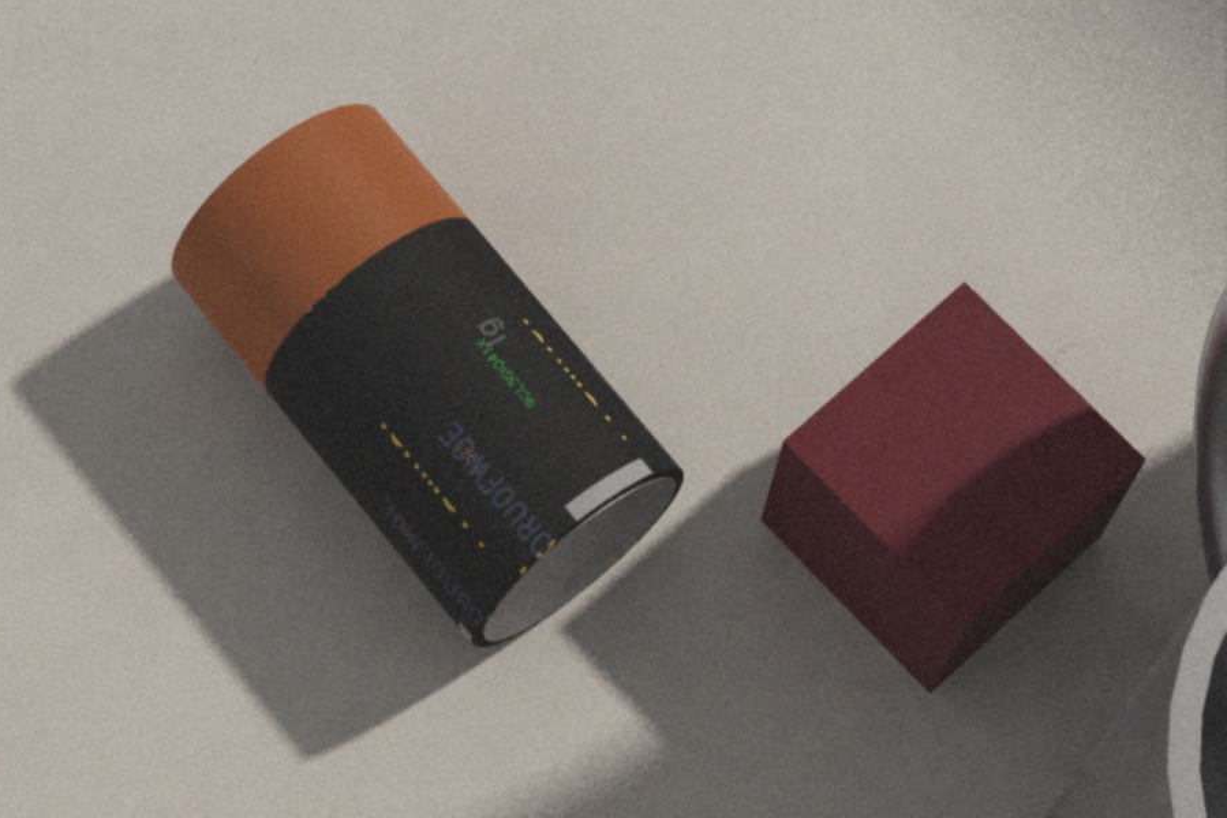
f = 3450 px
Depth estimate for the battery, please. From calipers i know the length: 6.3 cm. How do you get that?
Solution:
True size = 6.3 cm (your figure)
Endpoints: (246, 160), (596, 579)
Size in the image = sqrt((596 - 246)^2 + (579 - 160)^2) = 546 px
Distance = focal length * true size / size in the image = 3450 * 6.3 / 546 = 39.8 cm
